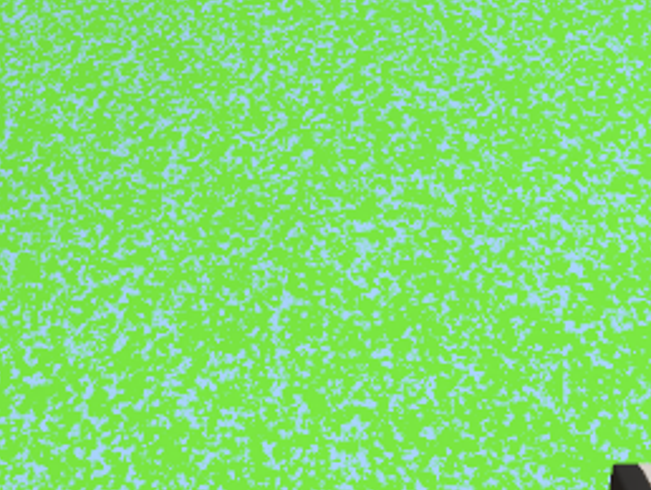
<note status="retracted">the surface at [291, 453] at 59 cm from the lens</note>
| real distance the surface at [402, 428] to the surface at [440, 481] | 0.9 cm |
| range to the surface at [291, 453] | 15.5 cm |
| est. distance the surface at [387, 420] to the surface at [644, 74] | 7.5 cm |
